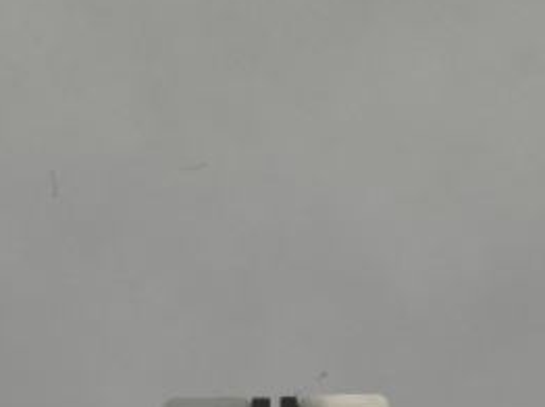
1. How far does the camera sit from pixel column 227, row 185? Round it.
22 cm
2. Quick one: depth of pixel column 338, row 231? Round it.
22 cm
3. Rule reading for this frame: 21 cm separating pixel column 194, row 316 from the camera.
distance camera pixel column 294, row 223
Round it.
20 cm
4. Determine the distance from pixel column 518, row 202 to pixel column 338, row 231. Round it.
3 cm
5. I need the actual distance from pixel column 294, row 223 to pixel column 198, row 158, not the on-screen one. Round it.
2 cm
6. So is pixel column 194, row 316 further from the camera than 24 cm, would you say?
No
